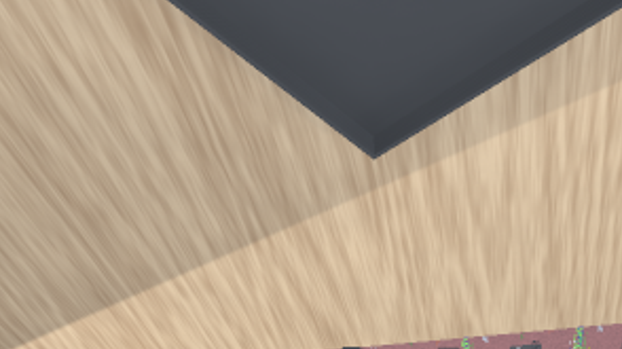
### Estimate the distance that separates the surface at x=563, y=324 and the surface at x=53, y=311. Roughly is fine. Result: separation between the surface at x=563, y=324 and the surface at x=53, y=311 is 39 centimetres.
39 centimetres

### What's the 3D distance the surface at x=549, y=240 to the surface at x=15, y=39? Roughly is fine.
34 centimetres

